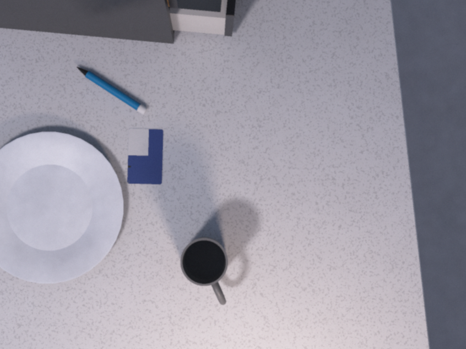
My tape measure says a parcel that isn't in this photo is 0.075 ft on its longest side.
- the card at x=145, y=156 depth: 4.7 ft
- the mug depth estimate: 4.7 ft
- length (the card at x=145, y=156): 0.3 ft
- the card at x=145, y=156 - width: 0.2 ft
